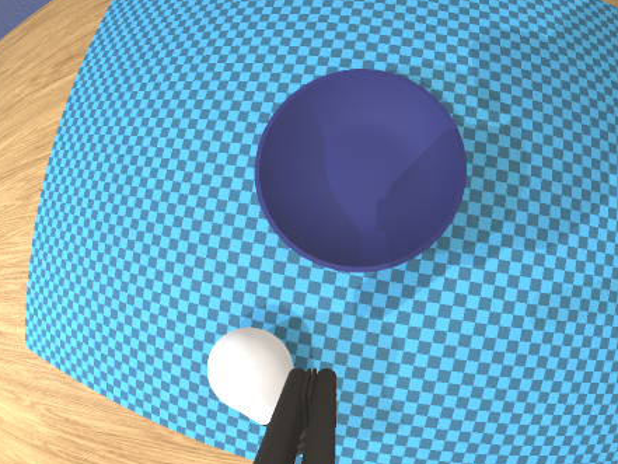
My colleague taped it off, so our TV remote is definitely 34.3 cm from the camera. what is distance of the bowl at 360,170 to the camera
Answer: 21.6 cm
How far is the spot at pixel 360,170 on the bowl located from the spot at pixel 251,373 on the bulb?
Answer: 13.5 cm
